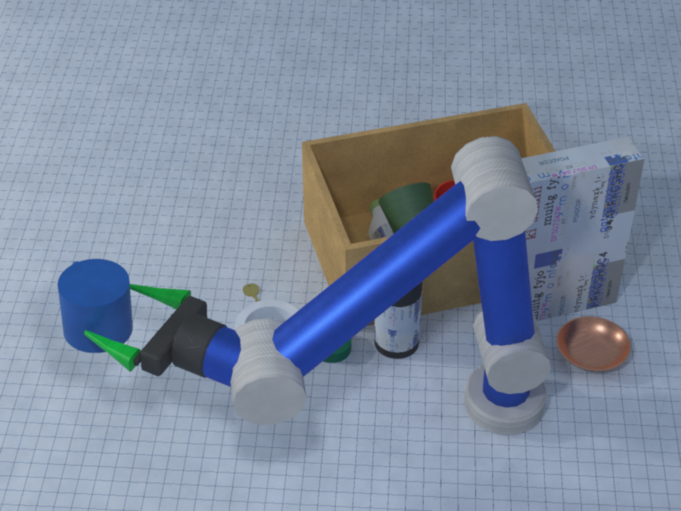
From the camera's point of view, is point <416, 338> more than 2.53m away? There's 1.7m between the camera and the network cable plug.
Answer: No
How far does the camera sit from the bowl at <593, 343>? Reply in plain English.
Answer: 2.08m, roughly.
